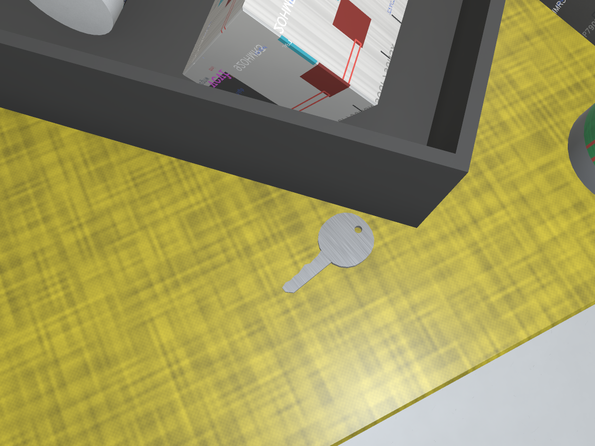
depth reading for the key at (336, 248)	9.1 inches
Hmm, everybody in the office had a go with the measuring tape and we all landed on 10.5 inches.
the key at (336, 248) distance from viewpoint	10.5 inches
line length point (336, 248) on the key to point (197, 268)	3.3 inches
